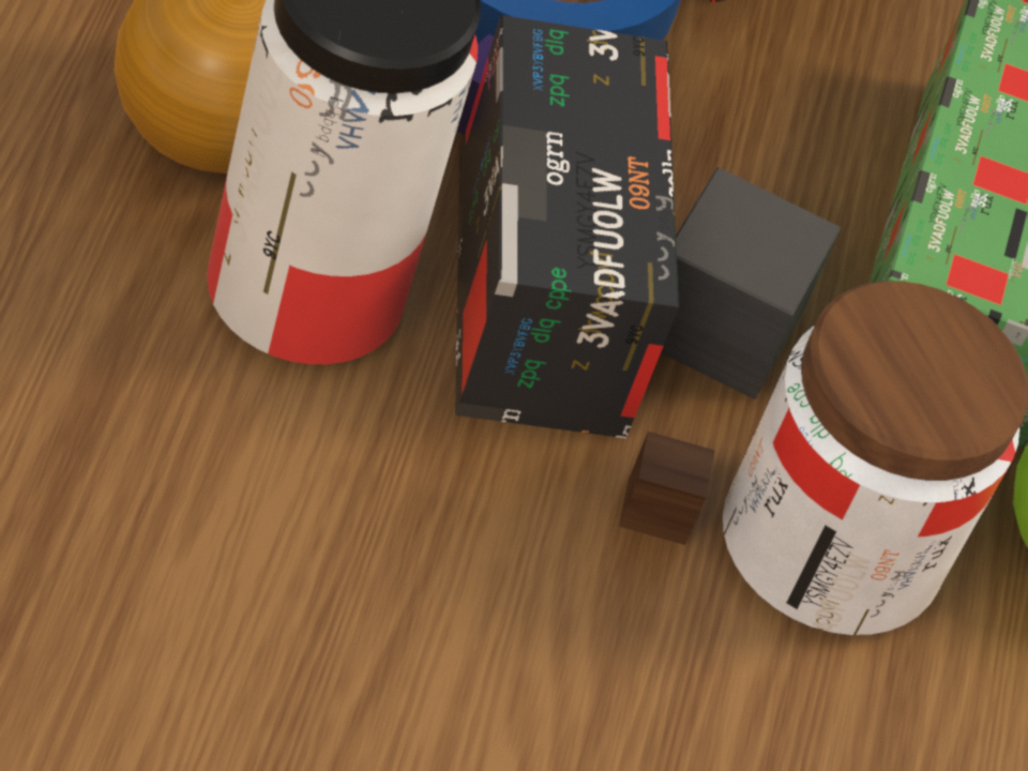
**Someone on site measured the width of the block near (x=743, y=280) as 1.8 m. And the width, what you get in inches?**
About 1.8in, going by the photo. Is 1.8 m a typo?

